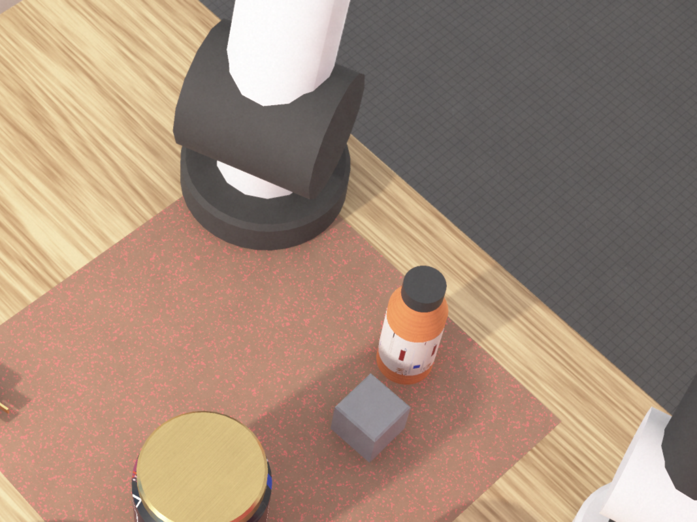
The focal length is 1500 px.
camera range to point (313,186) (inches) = 42.9
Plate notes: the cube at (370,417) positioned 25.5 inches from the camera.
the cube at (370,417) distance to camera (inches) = 25.5
